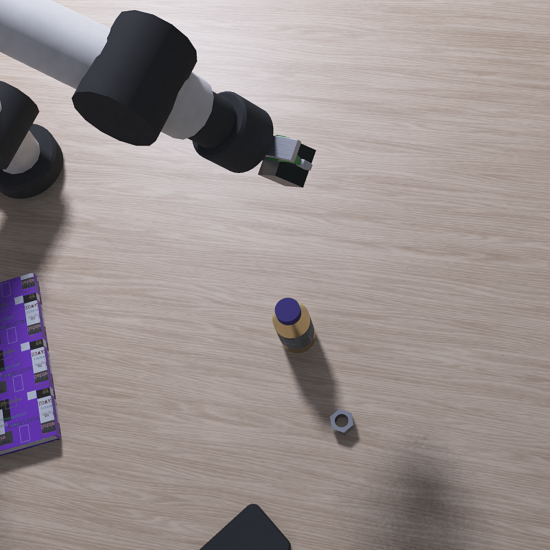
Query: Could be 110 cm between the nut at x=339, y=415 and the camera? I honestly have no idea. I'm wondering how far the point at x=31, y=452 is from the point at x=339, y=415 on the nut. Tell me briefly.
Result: I'd say 38.7 cm.
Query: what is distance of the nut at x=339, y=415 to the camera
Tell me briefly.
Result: 118.3 cm, roughly.
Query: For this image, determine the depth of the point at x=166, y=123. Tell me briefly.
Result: It's about 90 cm away.
